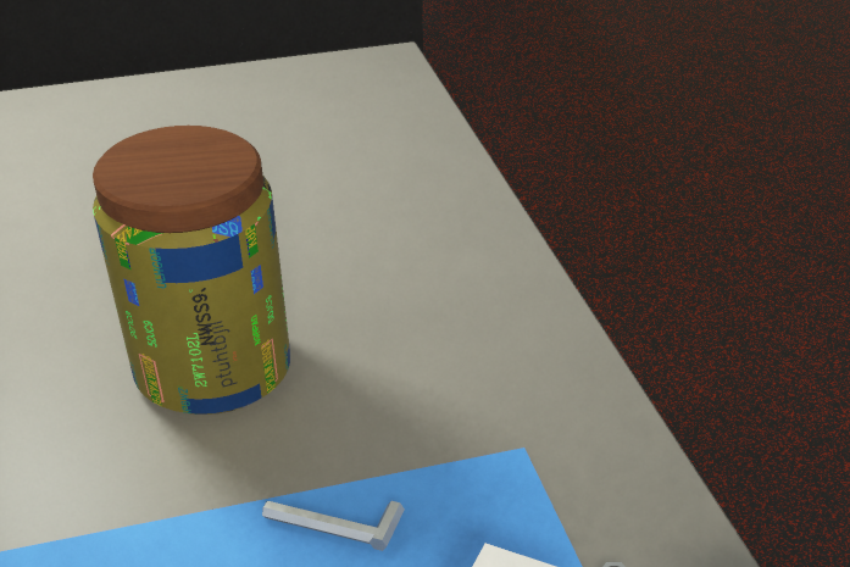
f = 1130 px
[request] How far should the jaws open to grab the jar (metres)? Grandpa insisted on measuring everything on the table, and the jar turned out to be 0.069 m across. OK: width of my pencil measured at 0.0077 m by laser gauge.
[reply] 0.069 m
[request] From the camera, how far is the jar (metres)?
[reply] 0.447 m
